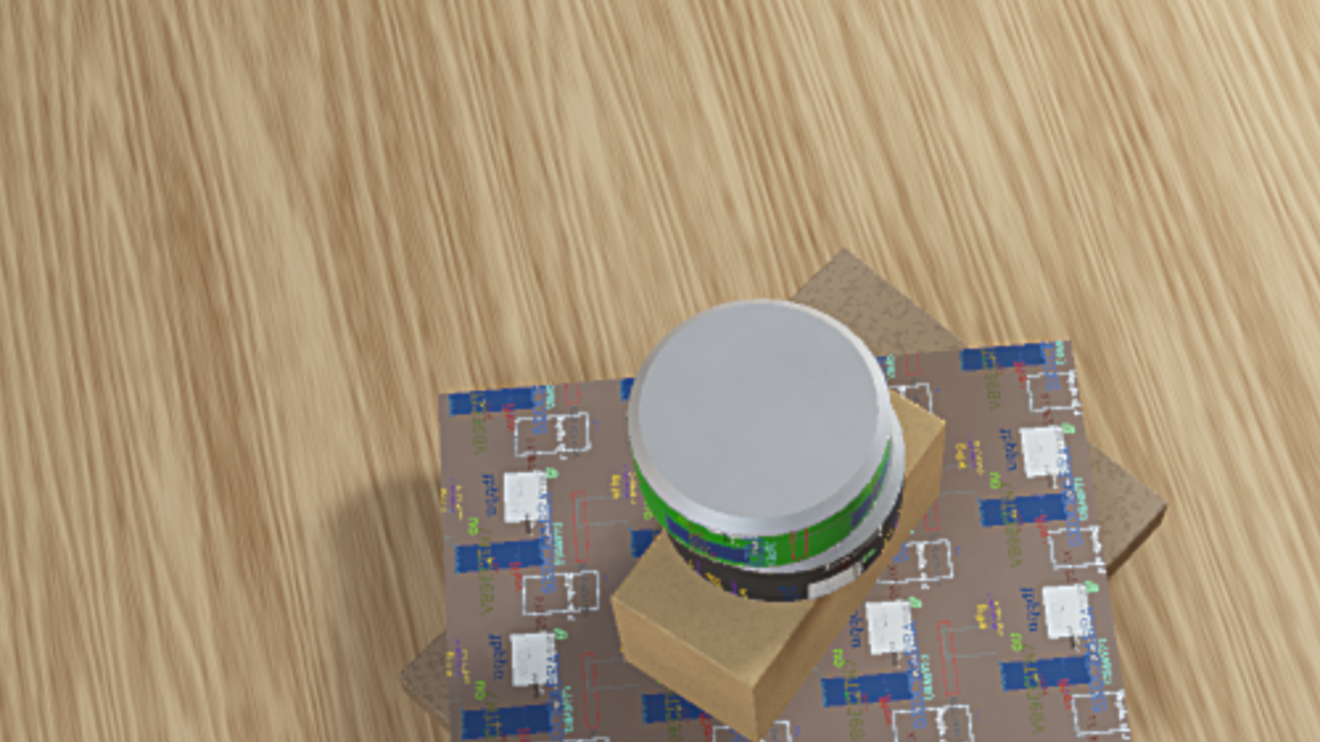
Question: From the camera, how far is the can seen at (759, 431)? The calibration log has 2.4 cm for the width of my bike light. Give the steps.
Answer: Real span ≈ 8.3 cm
Endpoints: (629, 433), (888, 433)
Apparent span = 888 − 629 = 259 px
Focal length ≈ 2340 px
Depth = focal length × real span / apparent span = 2340 × 8.3 / 259 = 75.0 cm
